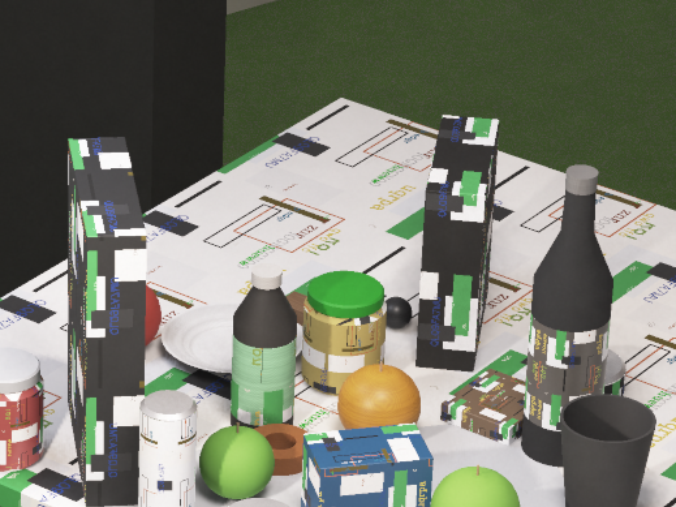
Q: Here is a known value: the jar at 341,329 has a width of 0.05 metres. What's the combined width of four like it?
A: 0.2 metres
